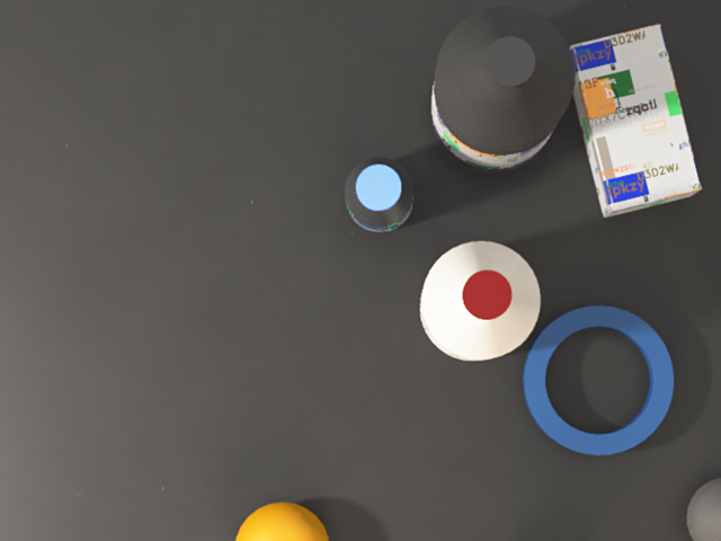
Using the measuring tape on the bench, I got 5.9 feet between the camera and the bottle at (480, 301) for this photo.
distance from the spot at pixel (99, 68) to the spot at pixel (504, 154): 1.2 feet.
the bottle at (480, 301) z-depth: 5.9 feet.
